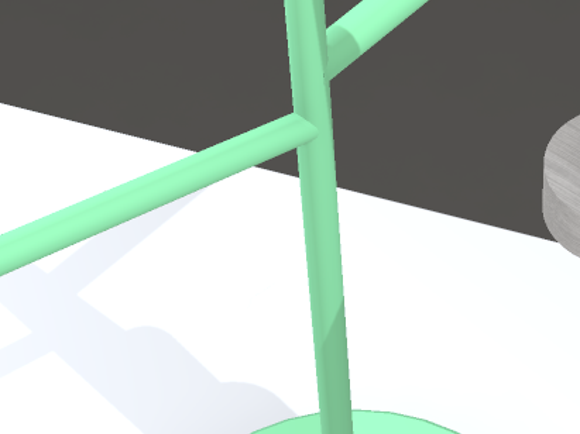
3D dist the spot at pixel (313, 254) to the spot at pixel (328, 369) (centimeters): 5.4
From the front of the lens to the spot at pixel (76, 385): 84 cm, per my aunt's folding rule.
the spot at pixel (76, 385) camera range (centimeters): 84
